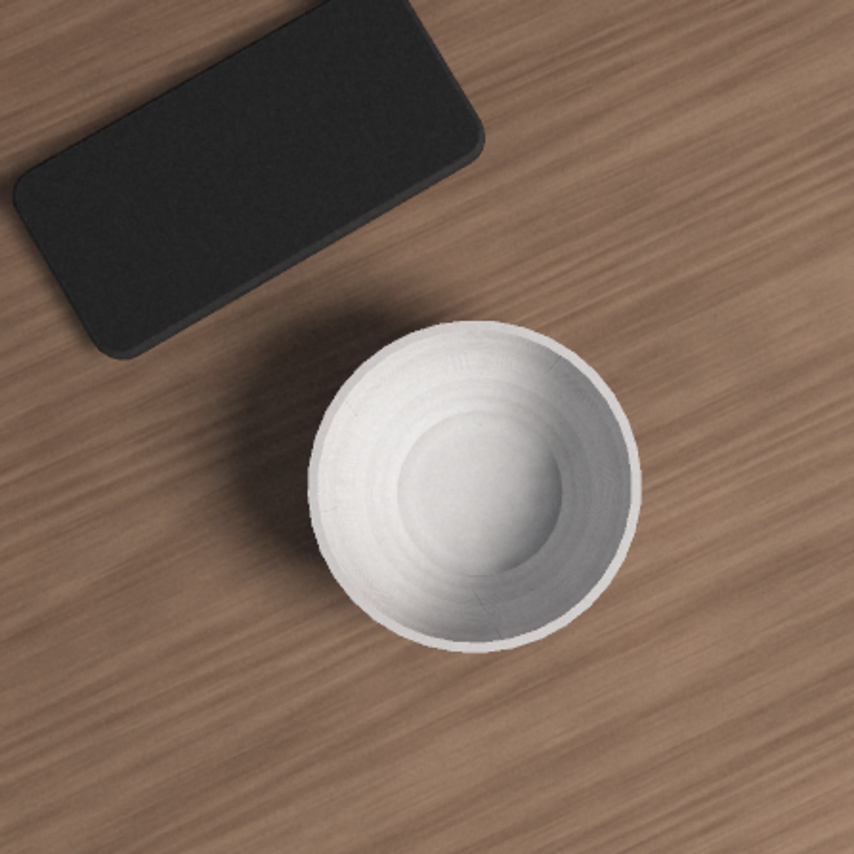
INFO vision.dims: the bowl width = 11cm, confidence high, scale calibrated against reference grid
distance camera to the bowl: 64cm
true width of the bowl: 11cm
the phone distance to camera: 64cm
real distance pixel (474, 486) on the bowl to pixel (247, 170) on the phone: 14cm
